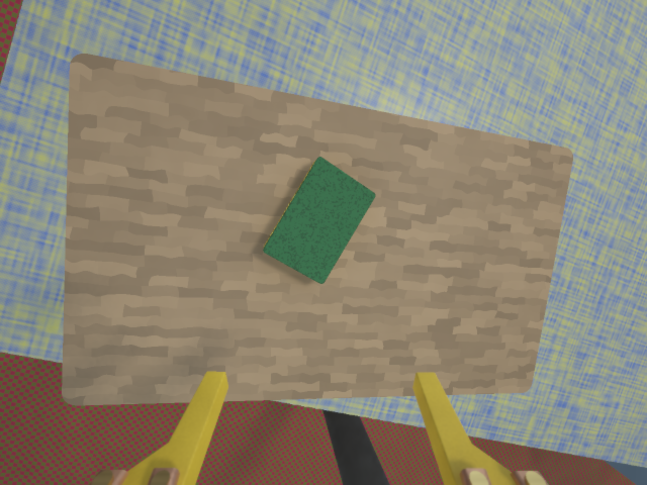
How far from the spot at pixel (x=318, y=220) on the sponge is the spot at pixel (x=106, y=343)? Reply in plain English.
It comes to 241 mm.
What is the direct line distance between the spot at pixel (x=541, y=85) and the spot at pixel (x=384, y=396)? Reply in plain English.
The distance is about 425 mm.
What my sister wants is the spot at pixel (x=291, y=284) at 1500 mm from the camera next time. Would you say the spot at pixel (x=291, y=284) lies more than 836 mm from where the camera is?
no
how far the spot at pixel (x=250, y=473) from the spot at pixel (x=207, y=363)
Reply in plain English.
It comes to 1171 mm.
